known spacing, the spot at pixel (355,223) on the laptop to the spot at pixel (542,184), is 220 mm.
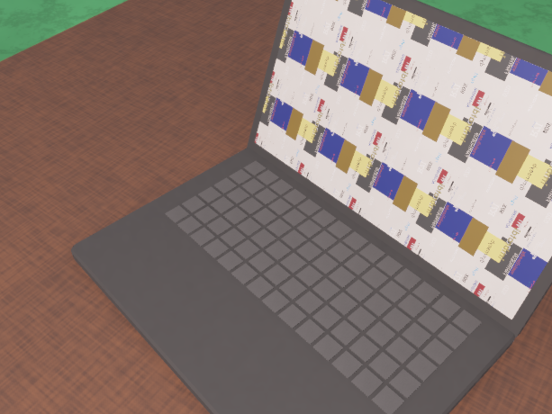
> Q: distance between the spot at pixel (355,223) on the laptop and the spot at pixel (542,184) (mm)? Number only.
220
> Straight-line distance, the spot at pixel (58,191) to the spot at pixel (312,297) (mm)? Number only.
369
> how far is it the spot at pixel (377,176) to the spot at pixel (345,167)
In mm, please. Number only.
46
